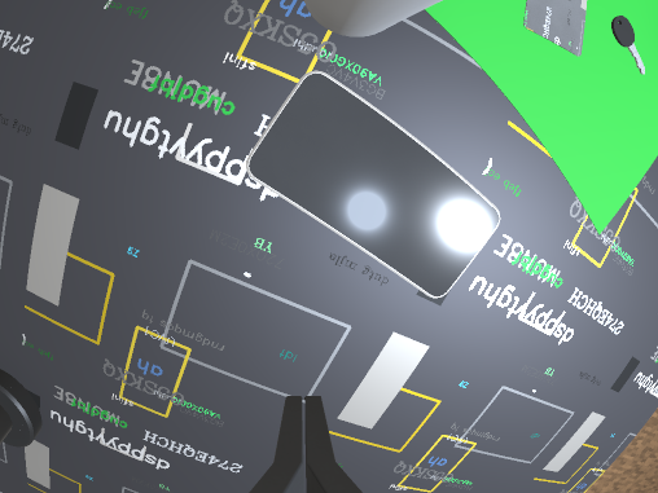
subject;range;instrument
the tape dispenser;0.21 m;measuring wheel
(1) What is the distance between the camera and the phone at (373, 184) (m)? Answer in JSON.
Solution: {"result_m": 0.231}
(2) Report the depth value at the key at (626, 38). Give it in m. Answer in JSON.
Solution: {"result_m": 0.214}
